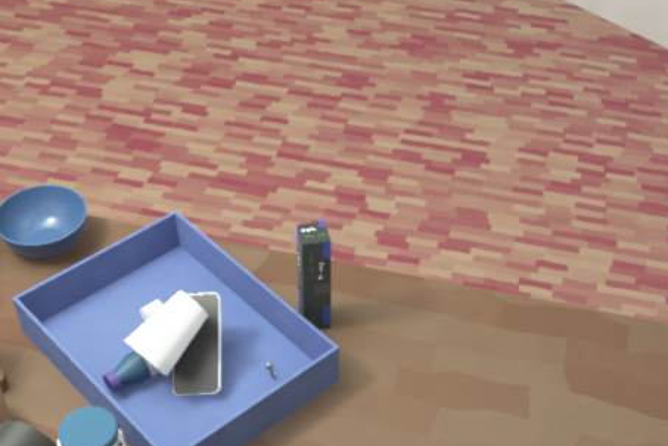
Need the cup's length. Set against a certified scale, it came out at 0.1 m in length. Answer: 0.1 m
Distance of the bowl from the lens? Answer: 1.71 m
